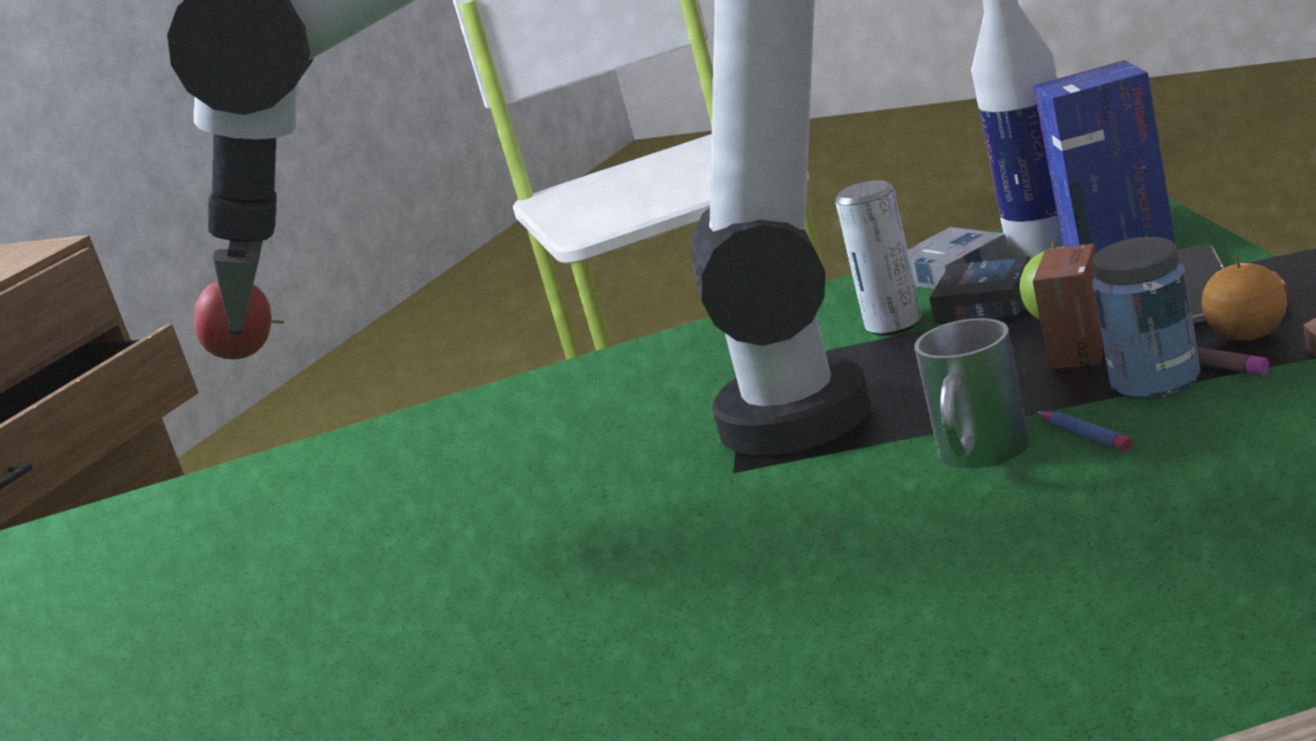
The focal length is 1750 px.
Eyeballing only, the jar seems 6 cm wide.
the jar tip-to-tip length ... 12 cm.
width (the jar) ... 7 cm.
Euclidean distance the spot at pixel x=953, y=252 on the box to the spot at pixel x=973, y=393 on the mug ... 41 cm.
